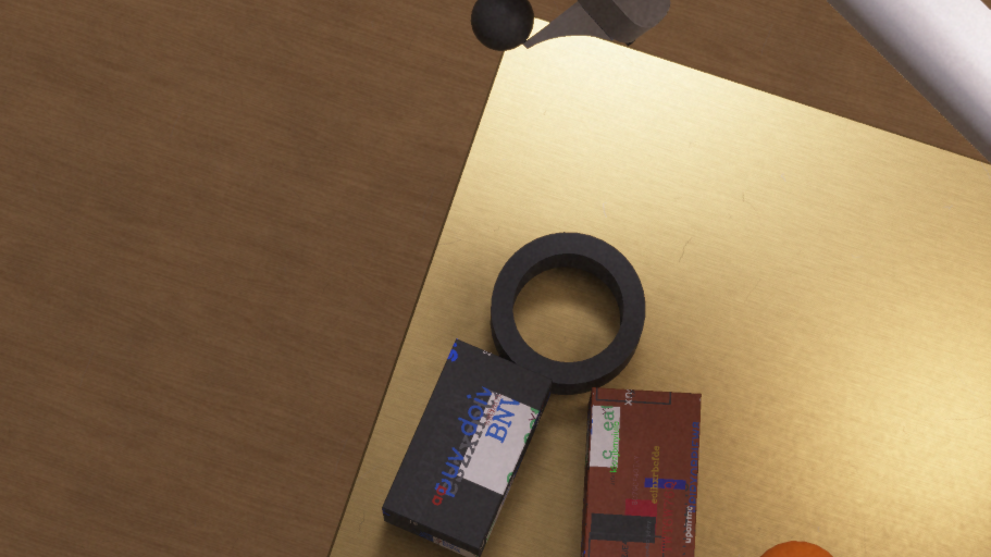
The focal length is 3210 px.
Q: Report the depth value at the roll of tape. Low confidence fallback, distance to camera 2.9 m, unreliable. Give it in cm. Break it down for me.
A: Real size ~ 10.8 cm
Opposite edges: (504, 264), (632, 356)
Size in pixels = sqrt((632 - 504)**2 + (356 - 264)**2) = 158 px
Distance from the camera = focal length * real size / size in pixels = 3210 * 10.8 / 158 = 219.4 cm
